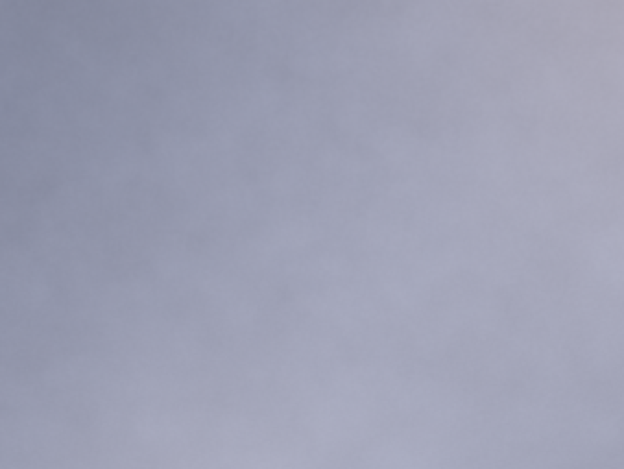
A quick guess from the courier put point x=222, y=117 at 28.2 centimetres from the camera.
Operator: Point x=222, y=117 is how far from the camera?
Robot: Depth: 21.5 centimetres.
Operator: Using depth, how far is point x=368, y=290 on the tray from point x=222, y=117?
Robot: It's about 4.9 centimetres.
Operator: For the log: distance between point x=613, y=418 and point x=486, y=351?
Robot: Straight line: 3.6 centimetres.
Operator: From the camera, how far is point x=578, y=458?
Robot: That's 24.7 centimetres.
